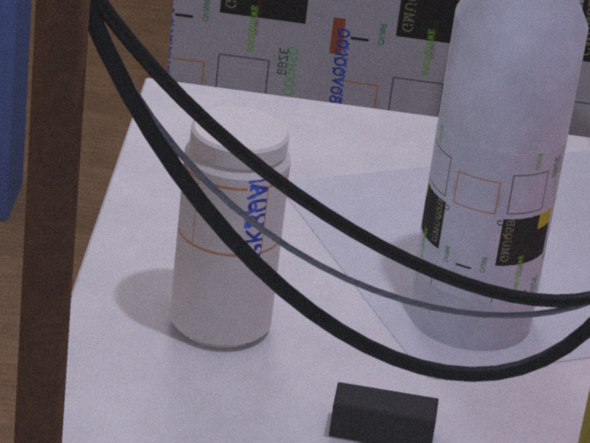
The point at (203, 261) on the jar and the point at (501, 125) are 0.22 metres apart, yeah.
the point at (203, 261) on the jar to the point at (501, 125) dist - 0.22 metres
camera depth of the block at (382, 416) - 1.35 metres
